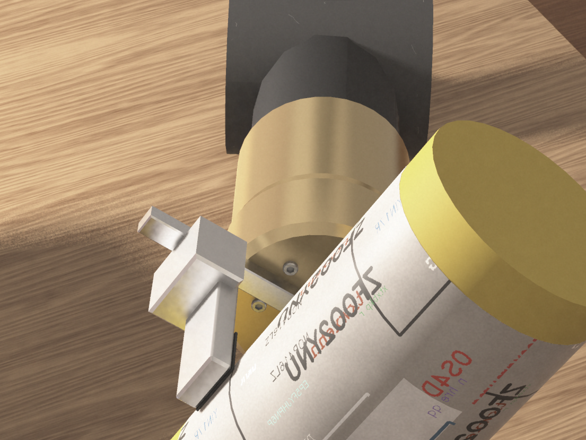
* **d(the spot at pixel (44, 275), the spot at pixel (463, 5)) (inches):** 13
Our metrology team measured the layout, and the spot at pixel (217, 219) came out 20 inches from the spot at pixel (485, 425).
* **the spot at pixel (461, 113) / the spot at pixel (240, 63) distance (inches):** 15
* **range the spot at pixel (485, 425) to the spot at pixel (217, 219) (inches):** 20
